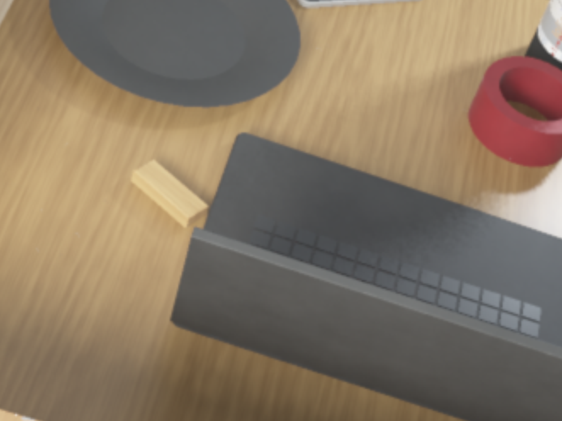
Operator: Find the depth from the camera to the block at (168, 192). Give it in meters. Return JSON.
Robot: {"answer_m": 1.34}
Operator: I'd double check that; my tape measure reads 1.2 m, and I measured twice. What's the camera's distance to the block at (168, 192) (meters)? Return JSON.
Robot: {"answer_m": 1.2}
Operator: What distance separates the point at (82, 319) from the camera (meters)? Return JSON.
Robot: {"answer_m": 1.12}
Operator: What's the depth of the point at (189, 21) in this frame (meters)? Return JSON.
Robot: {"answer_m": 1.36}
